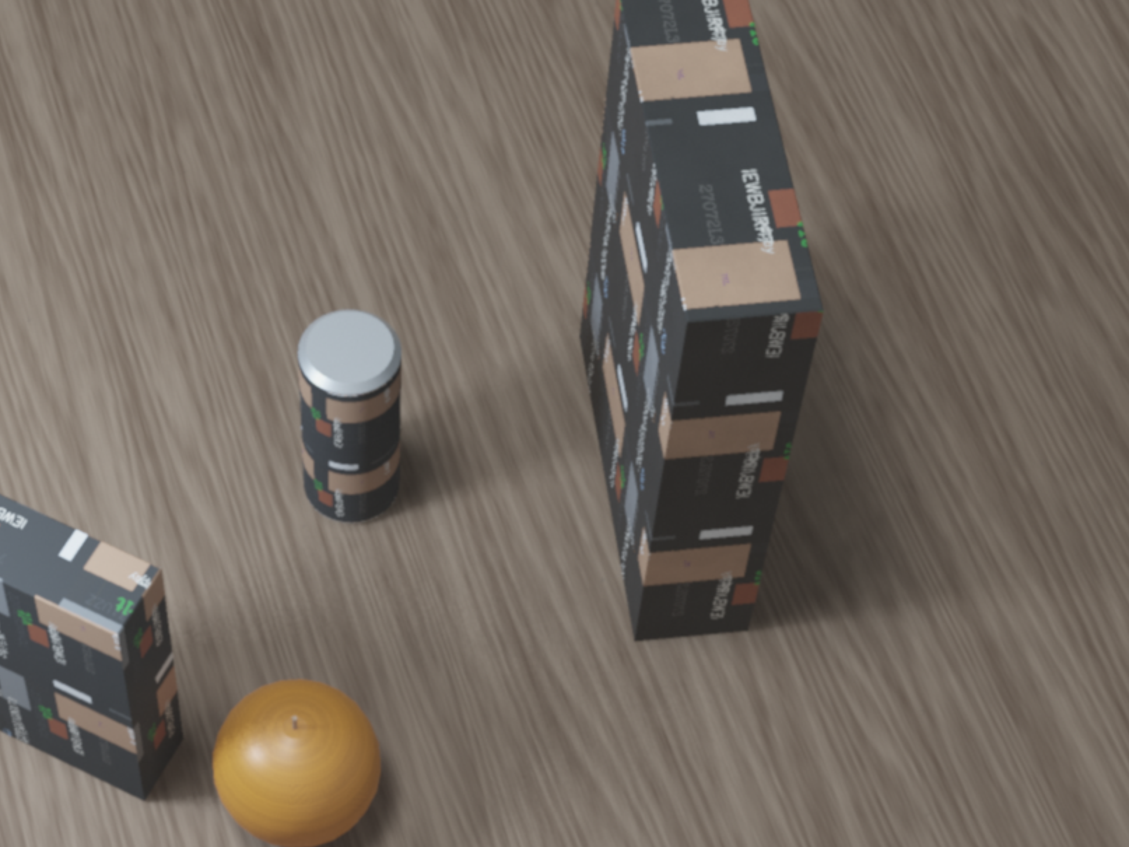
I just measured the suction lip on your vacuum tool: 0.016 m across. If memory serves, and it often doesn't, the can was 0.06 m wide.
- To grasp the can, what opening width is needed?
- 0.05 m, roughly.
